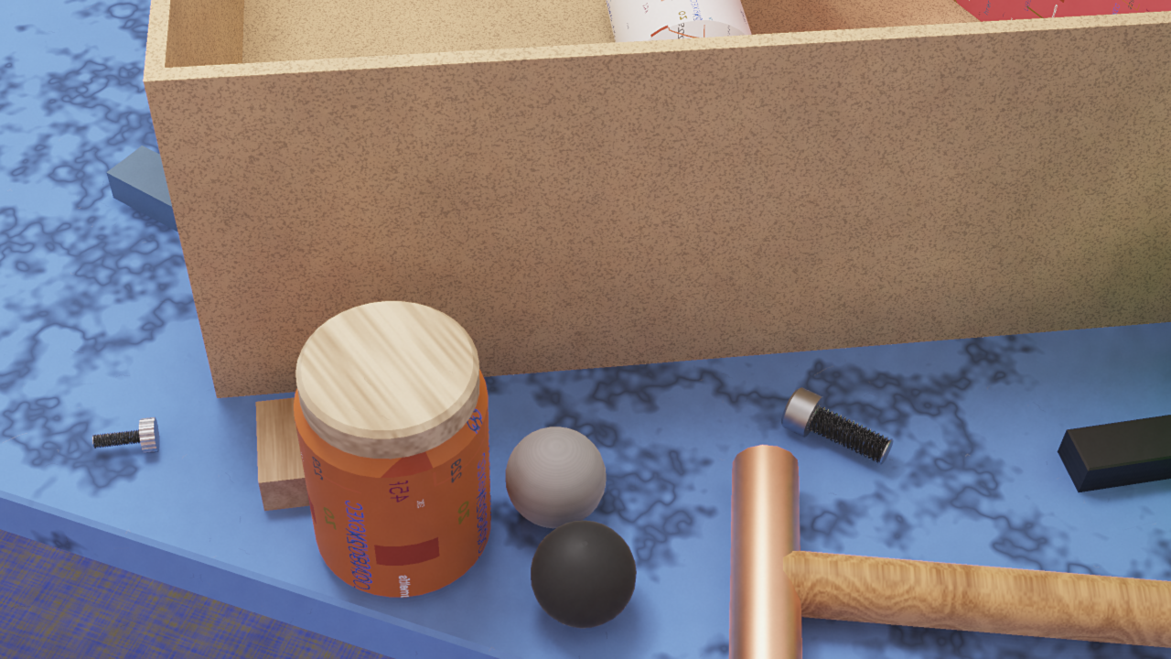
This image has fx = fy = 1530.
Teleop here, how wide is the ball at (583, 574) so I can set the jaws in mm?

39 mm

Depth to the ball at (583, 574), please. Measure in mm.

553 mm

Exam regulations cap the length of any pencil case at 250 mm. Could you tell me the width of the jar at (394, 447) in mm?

67 mm

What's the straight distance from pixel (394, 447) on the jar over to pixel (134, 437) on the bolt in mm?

161 mm

